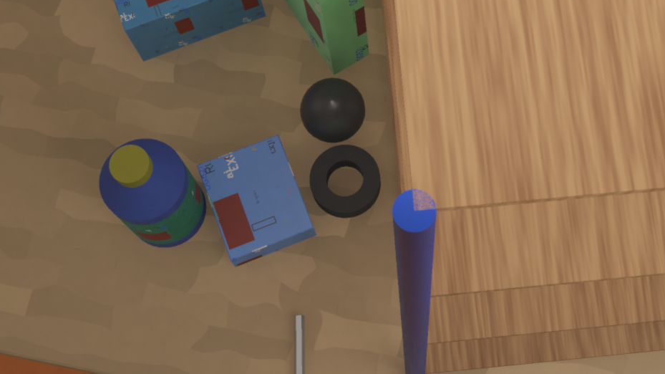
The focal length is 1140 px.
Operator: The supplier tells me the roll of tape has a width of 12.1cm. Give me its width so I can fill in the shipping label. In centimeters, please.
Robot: 12.1cm
